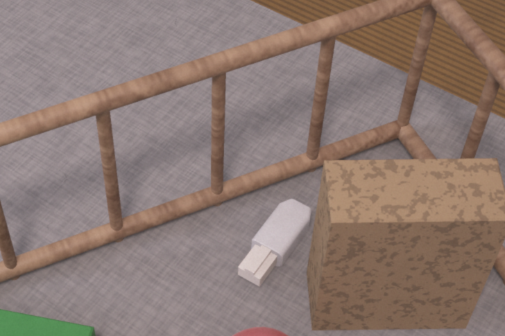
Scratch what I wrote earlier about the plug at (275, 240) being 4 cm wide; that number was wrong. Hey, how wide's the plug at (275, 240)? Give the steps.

Distance ≈ 44.5 cm
Endpoints: (258, 230), (290, 253)
Apparent size = √((290 − 258)² + (253 − 230)²) = 39 px
Focal length ≈ 980 px
Physical size = distance × apparent size ÷ focal length = 44.5 × 39 ÷ 980 = 1.8 cm
